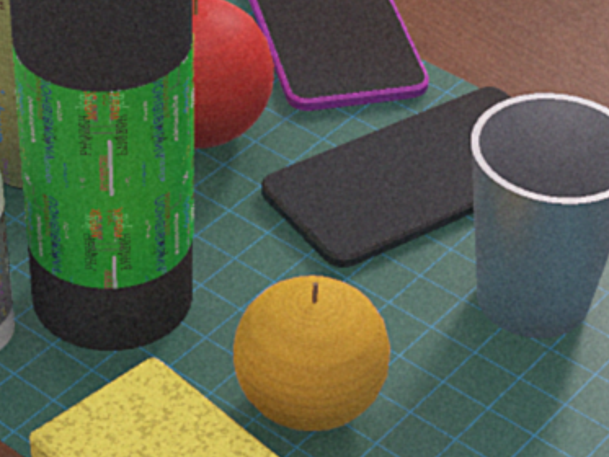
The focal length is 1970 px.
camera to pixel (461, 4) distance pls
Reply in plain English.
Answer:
Pixel (461, 4) sits about 1116 mm away.
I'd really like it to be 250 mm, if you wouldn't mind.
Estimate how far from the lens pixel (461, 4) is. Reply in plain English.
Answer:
Around 1116 mm.
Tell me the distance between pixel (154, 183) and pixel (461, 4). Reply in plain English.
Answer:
roughly 330 mm
